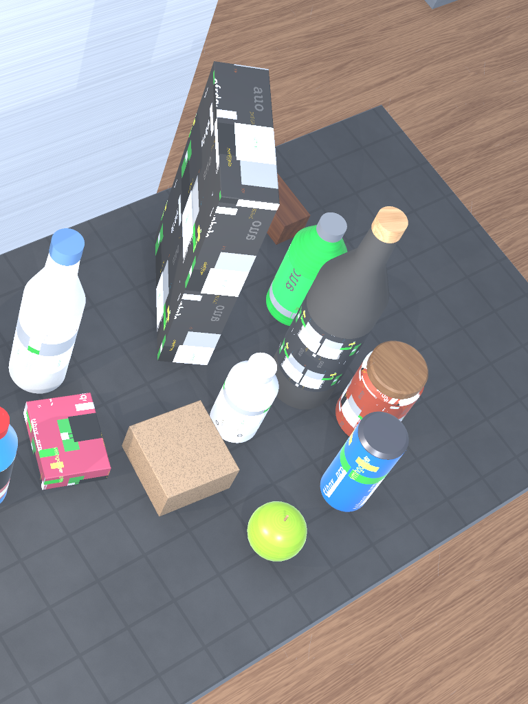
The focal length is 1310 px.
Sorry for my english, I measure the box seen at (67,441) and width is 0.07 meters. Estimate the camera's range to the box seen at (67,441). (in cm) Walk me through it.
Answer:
Physical size ≈ 7.0 cm, as given
Opposite edges: (32, 448), (100, 431)
Size in pixels = √((100 - 32)² + (448 - 431)²) = 70 px
Distance = focal length · physical size / size in pixels = 1310 · 7.0 / 70 = 131.0 cm
